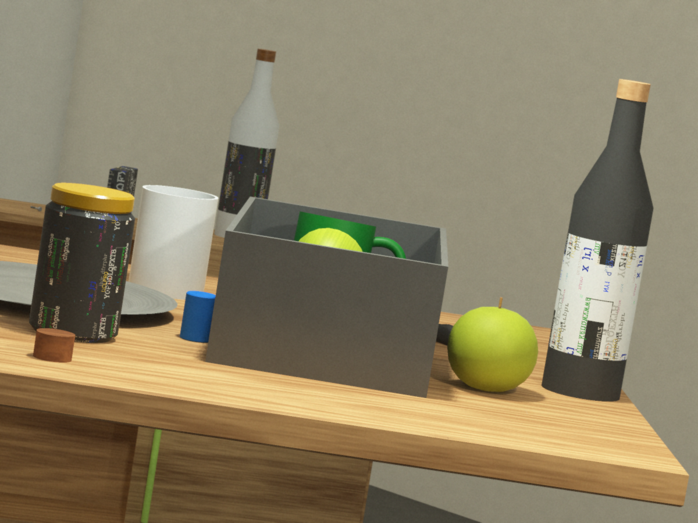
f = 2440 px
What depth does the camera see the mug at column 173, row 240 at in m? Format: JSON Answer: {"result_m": 2.5}
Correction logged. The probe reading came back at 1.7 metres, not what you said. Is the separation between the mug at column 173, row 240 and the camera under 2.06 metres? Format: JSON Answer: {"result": true}
